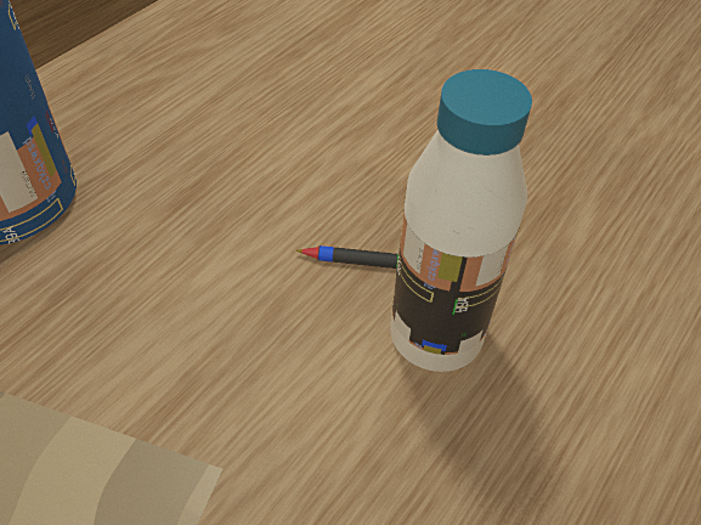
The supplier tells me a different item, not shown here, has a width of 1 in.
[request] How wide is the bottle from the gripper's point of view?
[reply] About 1.7 in
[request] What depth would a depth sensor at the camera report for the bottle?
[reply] About 9.8 in
